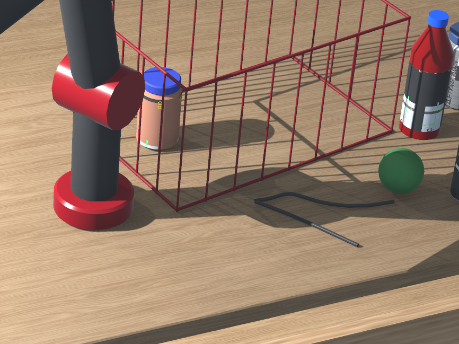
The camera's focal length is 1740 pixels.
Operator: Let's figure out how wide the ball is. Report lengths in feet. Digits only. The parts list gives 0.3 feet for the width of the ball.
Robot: 0.3
